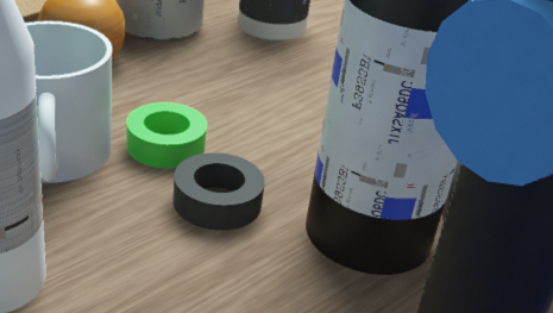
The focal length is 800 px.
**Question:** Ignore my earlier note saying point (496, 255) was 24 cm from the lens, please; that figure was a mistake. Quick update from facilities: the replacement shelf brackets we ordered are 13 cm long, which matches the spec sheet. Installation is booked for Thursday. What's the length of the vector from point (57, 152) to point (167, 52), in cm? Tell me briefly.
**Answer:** About 21 cm apart.

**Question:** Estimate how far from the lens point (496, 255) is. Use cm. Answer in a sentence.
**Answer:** It's about 27 cm away.

